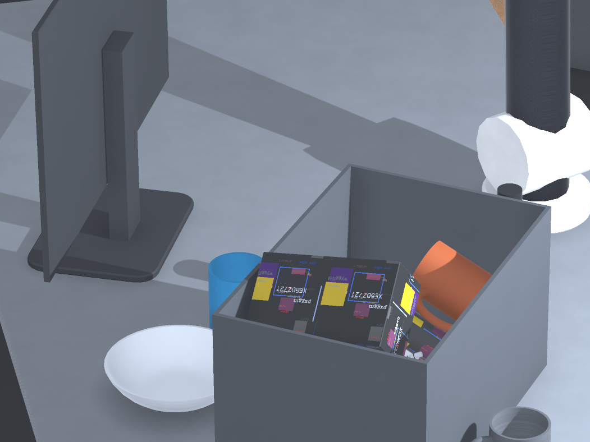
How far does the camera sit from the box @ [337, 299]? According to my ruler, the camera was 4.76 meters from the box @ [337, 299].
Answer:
4.76 meters
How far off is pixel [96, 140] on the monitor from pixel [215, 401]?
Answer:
approx. 0.6 meters
